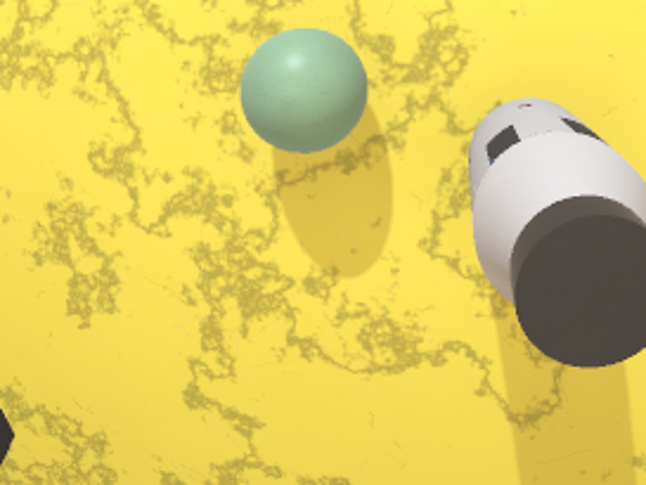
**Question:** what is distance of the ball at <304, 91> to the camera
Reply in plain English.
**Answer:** 185 mm.

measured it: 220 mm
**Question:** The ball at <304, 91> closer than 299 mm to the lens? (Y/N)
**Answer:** Y.

